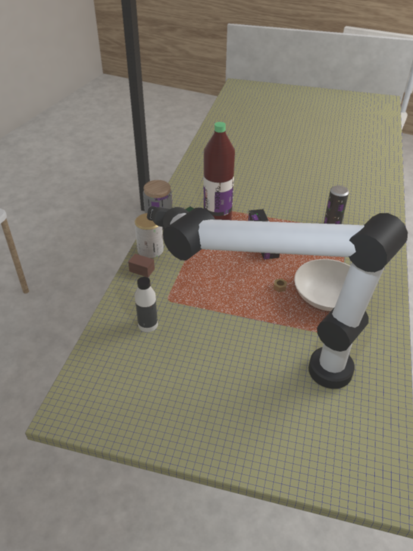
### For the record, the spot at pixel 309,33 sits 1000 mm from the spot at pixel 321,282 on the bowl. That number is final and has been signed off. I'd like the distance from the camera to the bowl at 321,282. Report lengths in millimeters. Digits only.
1045

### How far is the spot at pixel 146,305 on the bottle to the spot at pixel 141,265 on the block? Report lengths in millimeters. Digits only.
161

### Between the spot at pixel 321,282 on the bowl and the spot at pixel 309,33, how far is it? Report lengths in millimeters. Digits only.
1000

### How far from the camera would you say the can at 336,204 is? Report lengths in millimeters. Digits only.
1122

